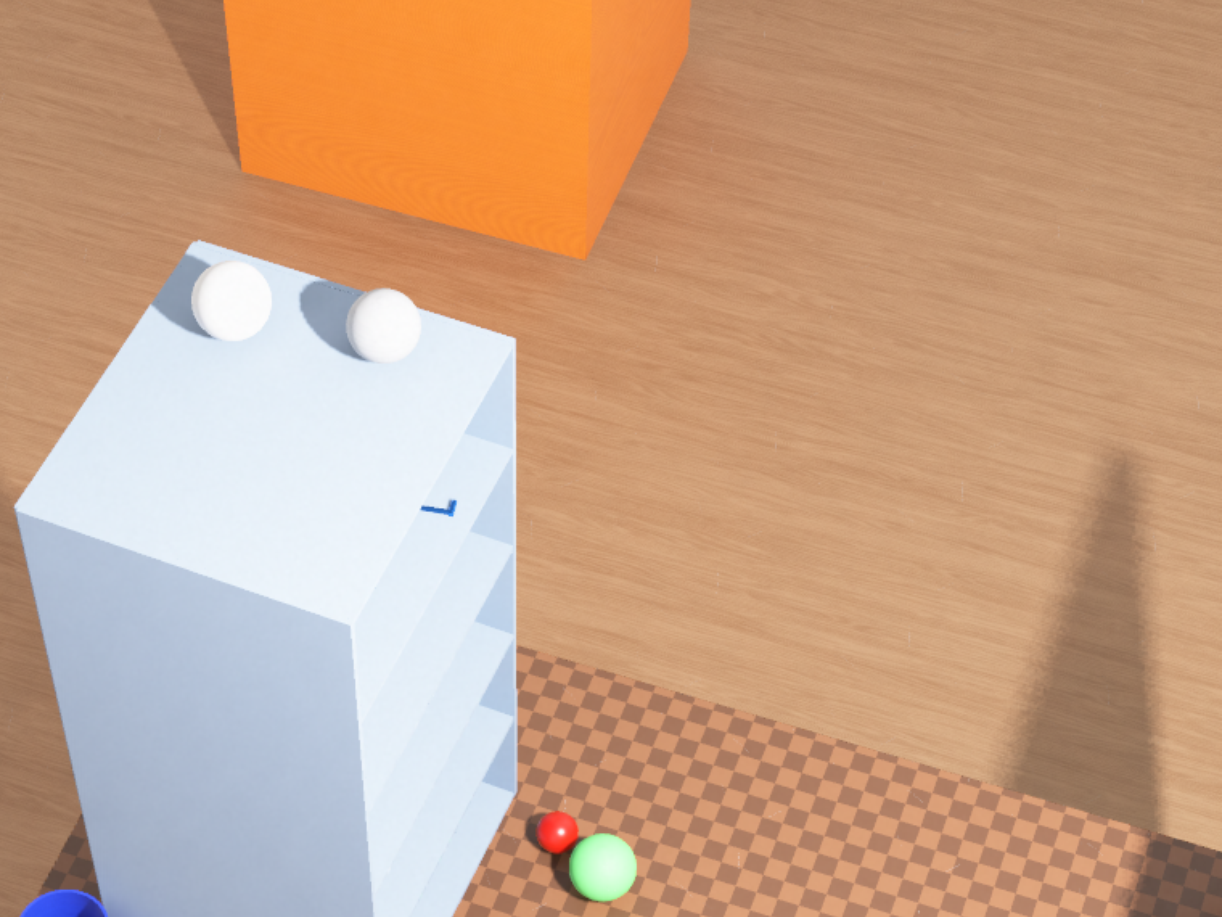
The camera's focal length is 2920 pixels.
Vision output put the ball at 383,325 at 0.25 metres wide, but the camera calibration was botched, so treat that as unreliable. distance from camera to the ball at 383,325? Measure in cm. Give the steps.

Real size ≈ 6.1 cm
Edge pixels: (357, 300), (409, 352)
Apparent size = √((409 - 357)² + (352 - 300)²) = 74 px
Depth = focal length · real size / apparent size = 2920 · 6.1 / 74 = 240.7 cm
